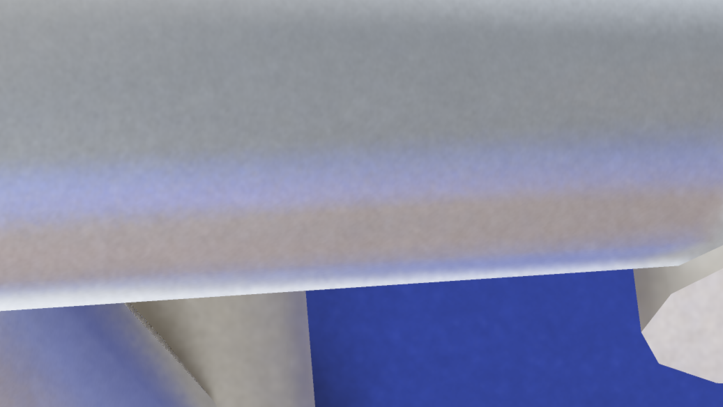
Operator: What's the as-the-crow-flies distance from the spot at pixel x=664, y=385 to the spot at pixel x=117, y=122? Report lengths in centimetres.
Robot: 32.5 centimetres
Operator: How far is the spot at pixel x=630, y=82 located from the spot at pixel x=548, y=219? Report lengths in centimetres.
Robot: 2.6 centimetres
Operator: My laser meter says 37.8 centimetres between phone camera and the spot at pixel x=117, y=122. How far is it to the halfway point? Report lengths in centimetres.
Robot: 18.9 centimetres
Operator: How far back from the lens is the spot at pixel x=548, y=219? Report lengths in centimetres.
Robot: 44.6 centimetres
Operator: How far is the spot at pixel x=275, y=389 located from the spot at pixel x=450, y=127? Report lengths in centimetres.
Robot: 14.9 centimetres
